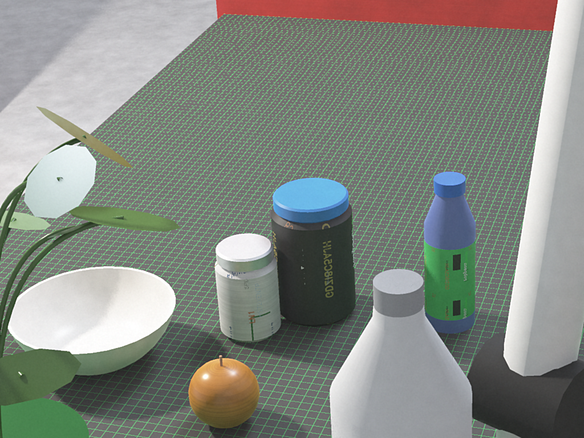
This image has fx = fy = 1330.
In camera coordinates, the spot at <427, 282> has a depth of 1.3 m.
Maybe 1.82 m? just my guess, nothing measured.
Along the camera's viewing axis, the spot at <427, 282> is 1.3 m out.
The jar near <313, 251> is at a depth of 1.29 m.
